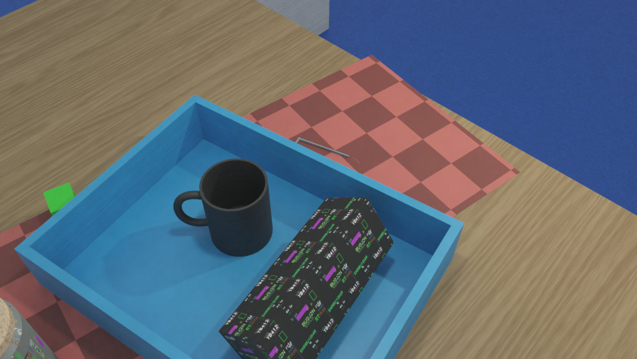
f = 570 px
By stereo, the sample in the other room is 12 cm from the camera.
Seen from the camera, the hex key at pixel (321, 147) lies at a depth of 83 cm.
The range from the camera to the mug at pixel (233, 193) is 73 cm.
